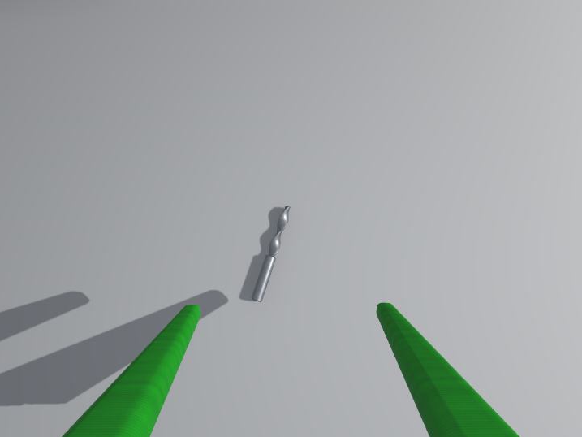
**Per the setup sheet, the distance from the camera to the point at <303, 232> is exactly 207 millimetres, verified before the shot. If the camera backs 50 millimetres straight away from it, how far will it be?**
257 millimetres

